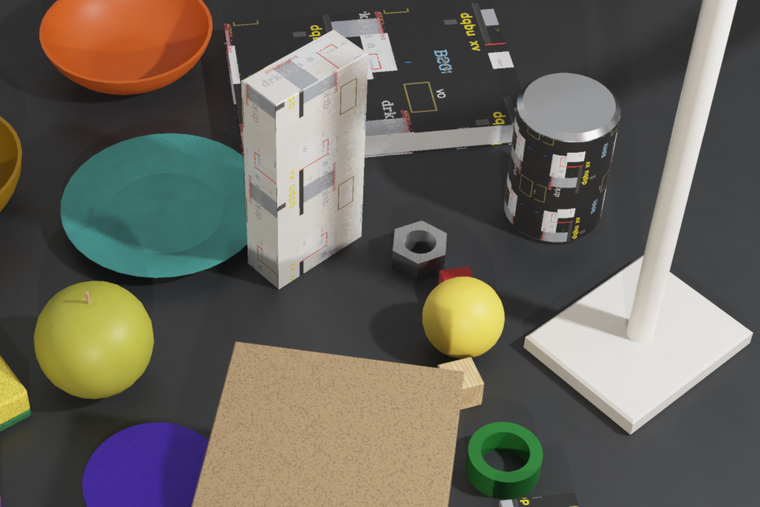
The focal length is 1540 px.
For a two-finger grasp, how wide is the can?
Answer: approximately 72 millimeters
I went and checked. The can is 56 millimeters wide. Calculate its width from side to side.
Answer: 56 millimeters
